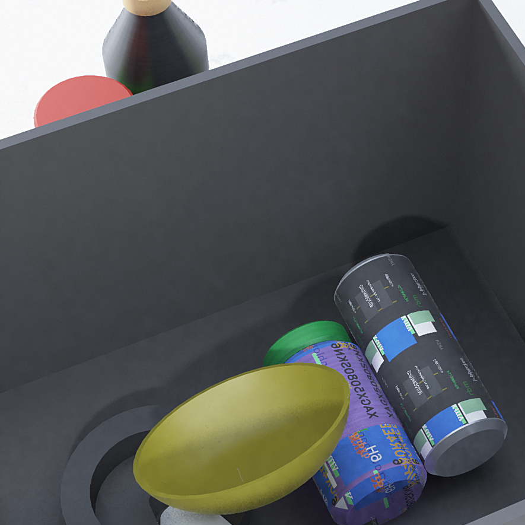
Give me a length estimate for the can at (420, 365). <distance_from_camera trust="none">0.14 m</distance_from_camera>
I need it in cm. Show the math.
Depth ≈ 93.2 cm
Opposite edges: (364, 260), (476, 466)
Span in the image = sqrt((476 - 364)^2 + (466 - 260)^2) = 234 px
Focal length ≈ 1580 px
Real span = depth * span in the image / focal length = 93.2 * 234 / 1580 = 13.8 cm
